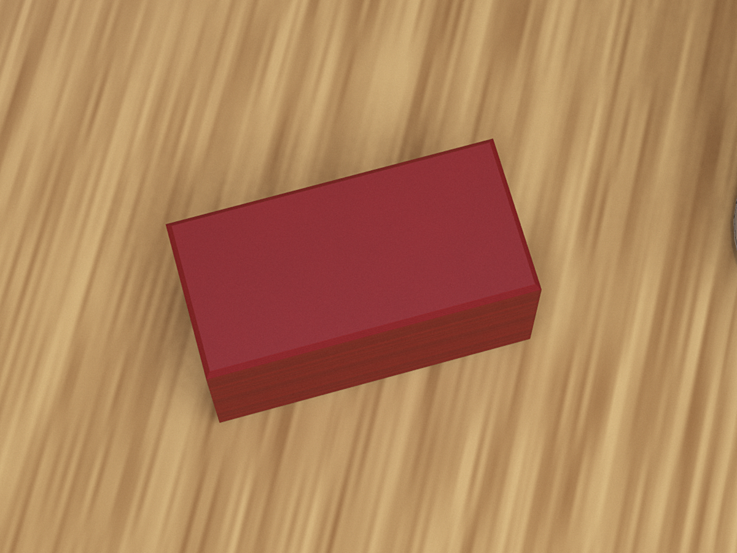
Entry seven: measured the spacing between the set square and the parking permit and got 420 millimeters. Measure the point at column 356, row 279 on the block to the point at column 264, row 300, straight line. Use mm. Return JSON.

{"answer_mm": 21}

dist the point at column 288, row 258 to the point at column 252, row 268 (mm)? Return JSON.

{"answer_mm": 8}

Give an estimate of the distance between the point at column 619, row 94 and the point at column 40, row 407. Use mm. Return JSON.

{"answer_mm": 166}

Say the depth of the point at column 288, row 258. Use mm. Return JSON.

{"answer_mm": 463}

